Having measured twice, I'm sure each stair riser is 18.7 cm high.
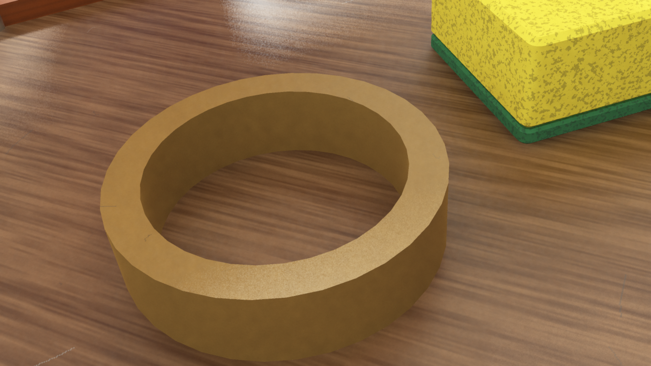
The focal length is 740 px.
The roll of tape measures 9 cm across.
